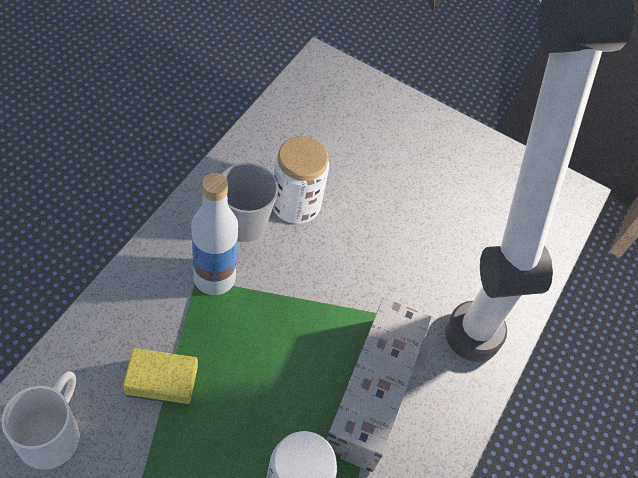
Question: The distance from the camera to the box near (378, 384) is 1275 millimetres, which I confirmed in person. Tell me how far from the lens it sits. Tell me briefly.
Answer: 1275 millimetres.

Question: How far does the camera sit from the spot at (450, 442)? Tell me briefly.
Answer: 1337 millimetres.

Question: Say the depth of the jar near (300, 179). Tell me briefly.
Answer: 1410 millimetres.

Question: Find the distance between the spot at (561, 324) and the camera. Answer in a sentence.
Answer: It's 2561 millimetres away.

